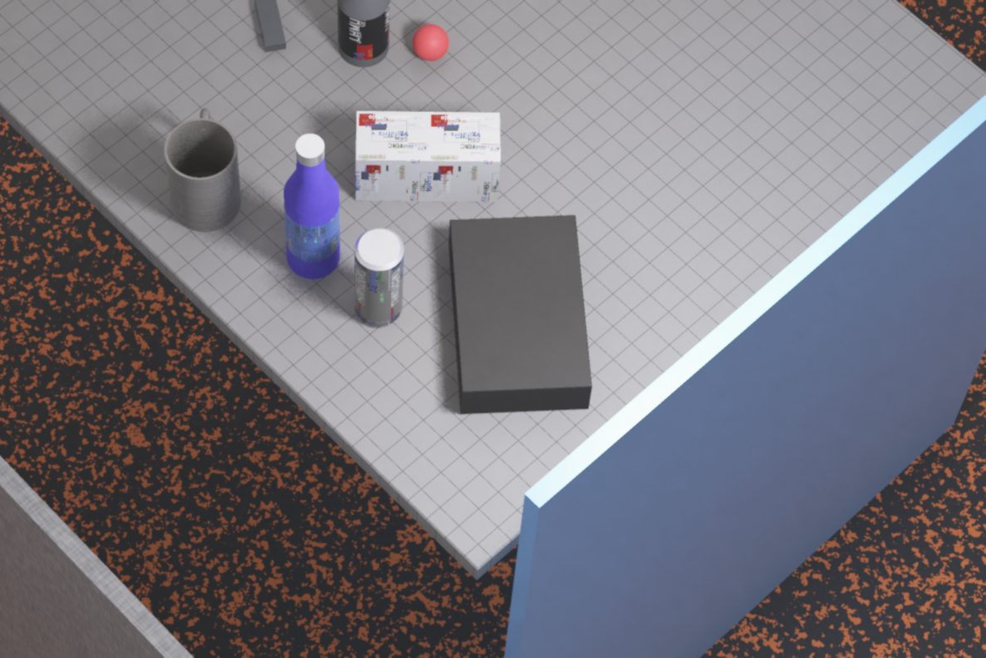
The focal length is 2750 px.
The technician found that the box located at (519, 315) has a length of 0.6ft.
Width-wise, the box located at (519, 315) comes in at 0.4ft.
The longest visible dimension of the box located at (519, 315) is 0.6ft.
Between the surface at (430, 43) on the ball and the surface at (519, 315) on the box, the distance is 1ft.
